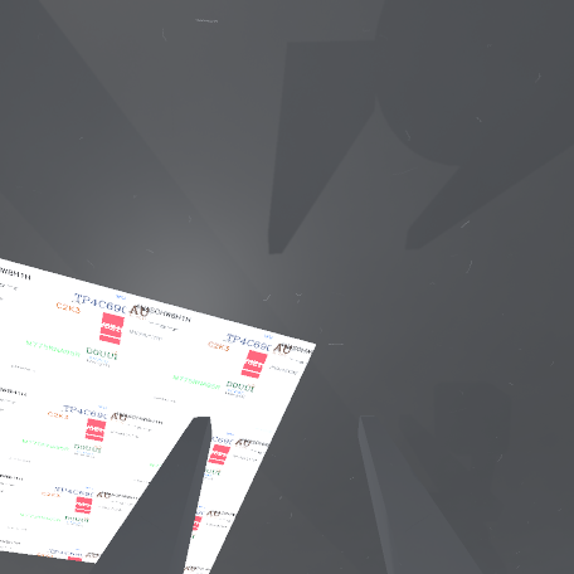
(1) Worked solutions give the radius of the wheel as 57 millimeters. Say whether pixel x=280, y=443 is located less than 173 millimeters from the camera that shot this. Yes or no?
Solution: no
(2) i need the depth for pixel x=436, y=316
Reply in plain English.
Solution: 225 millimeters or so.
